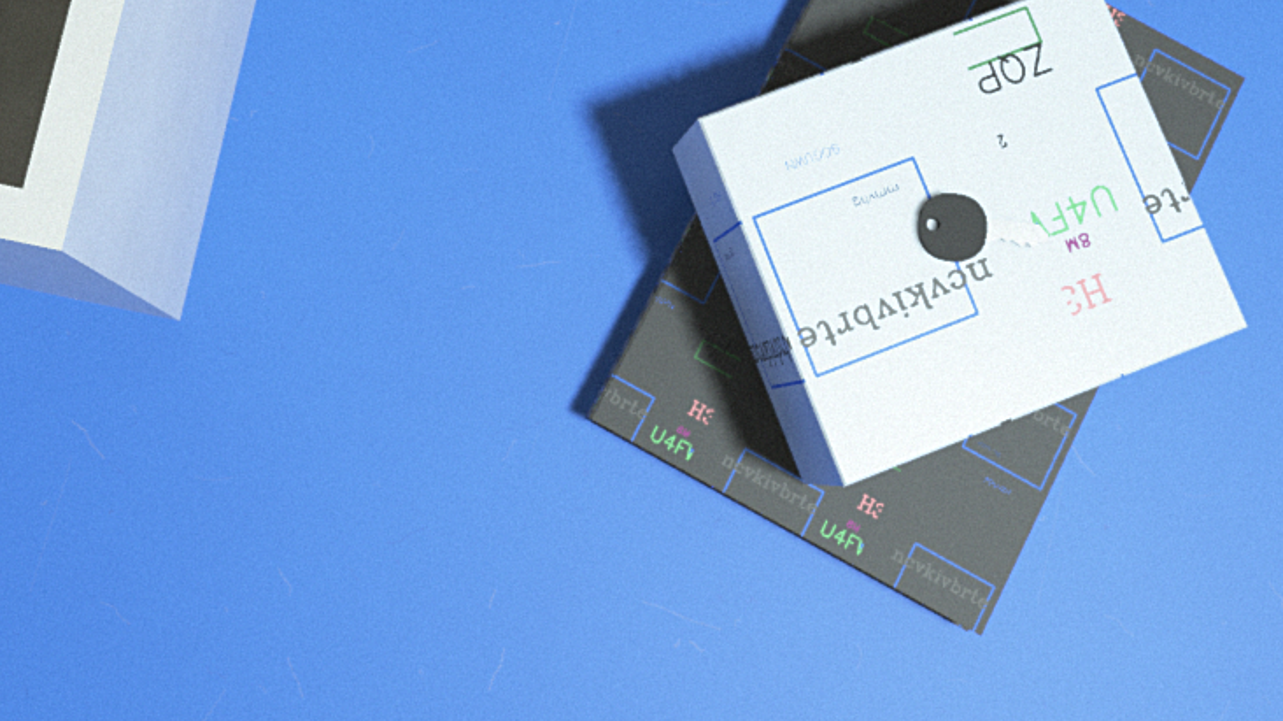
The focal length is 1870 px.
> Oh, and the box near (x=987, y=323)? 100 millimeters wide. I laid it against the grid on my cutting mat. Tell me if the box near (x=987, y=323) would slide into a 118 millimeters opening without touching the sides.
Yep.
